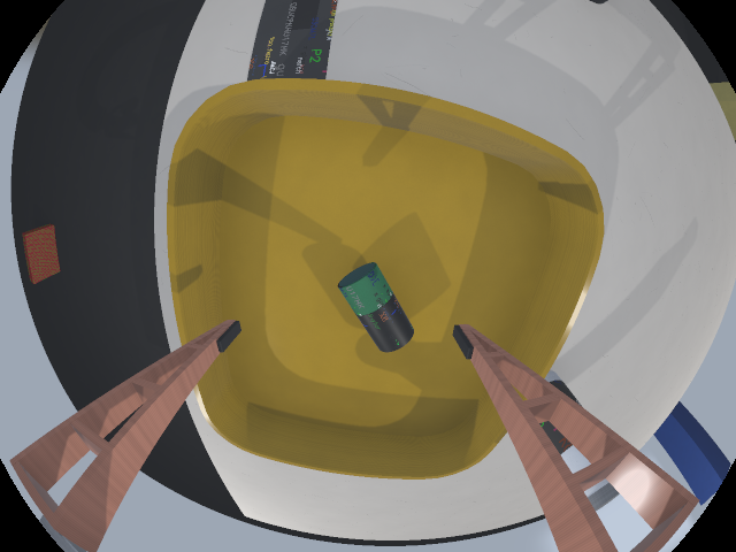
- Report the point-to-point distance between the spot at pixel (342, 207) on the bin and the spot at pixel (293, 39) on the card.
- about 12 centimetres
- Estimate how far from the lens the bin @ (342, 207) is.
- about 15 centimetres
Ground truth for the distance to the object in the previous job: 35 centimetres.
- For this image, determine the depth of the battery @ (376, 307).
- about 14 centimetres
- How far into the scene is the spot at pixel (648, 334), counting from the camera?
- about 18 centimetres
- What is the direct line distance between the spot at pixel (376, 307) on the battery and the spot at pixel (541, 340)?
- about 11 centimetres
